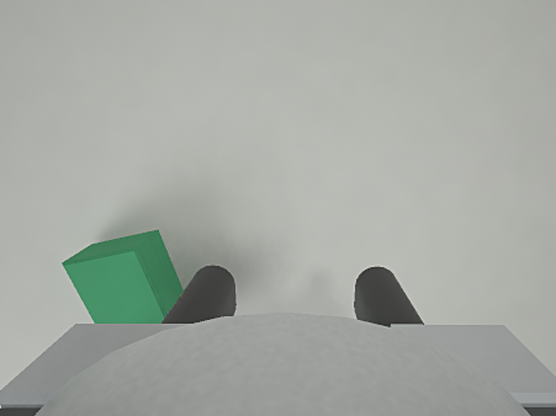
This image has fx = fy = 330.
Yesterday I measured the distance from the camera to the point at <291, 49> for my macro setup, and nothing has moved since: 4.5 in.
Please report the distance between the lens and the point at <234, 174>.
roughly 5 in
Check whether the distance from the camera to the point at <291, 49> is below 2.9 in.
no
